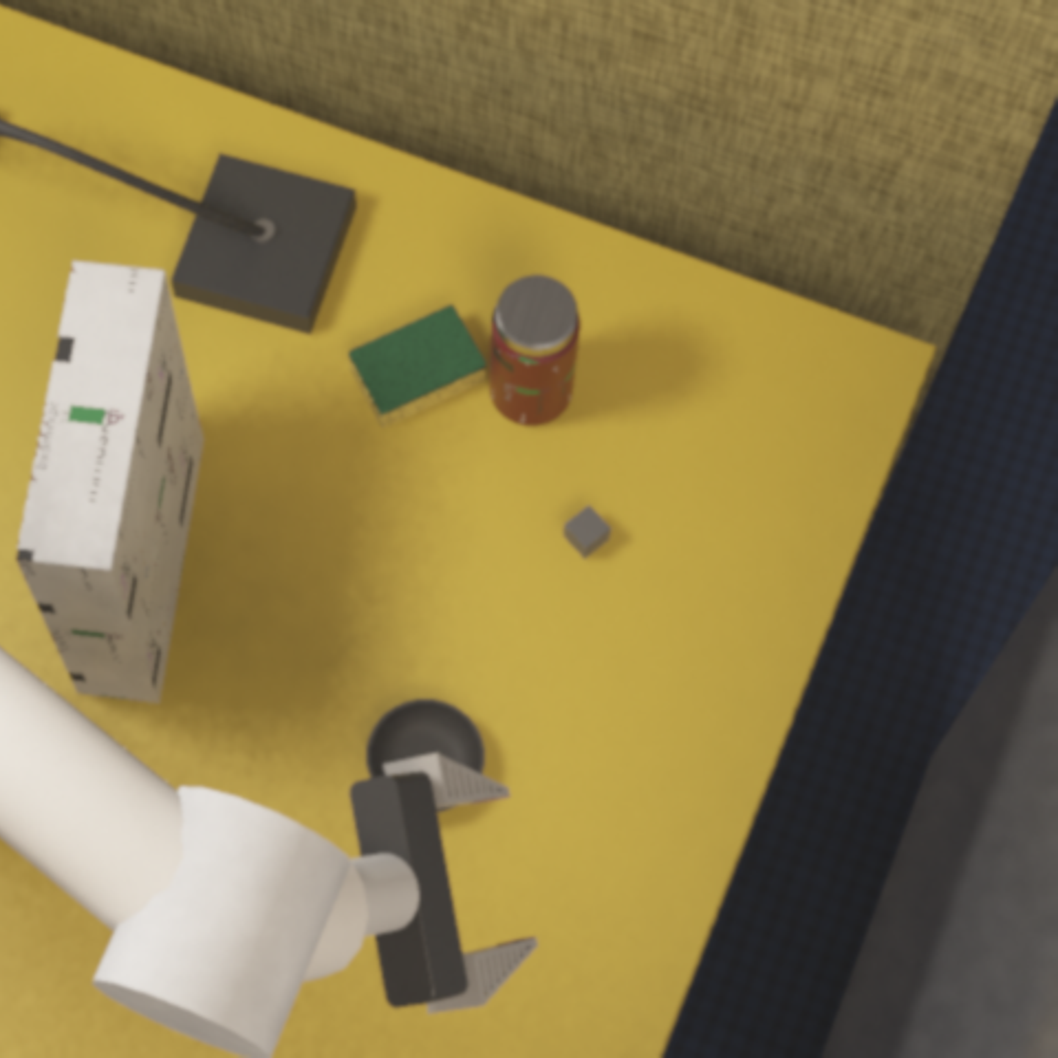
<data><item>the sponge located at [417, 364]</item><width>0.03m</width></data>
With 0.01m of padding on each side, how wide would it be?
0.05m
